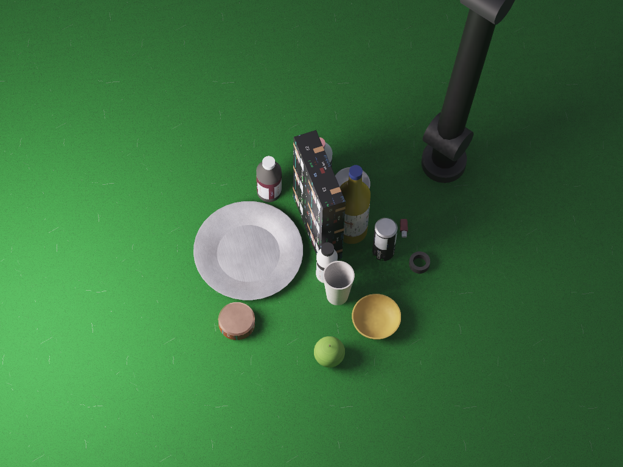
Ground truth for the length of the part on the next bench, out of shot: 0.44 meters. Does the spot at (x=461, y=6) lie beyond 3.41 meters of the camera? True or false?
True

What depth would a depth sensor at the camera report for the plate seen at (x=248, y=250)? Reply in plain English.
The depth at the plate seen at (x=248, y=250) is 4.24 meters.

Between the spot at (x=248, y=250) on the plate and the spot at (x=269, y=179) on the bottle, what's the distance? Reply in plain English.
In the real scene, the spot at (x=248, y=250) on the plate and the spot at (x=269, y=179) on the bottle are separated by 0.18 meters, point to point.

